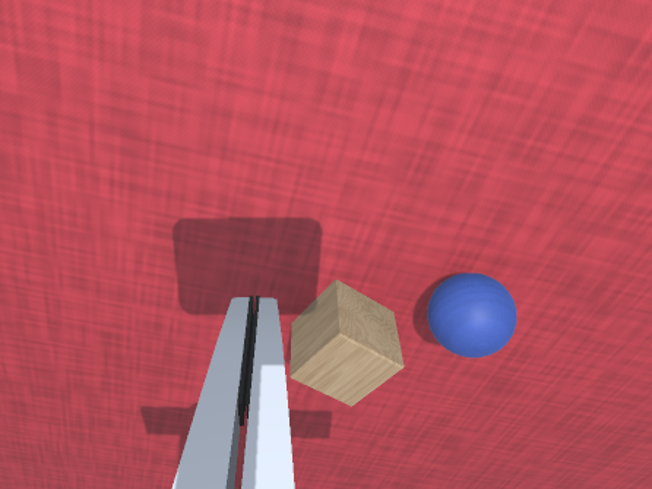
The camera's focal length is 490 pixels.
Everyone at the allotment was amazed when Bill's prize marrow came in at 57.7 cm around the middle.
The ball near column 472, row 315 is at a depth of 23.5 cm.
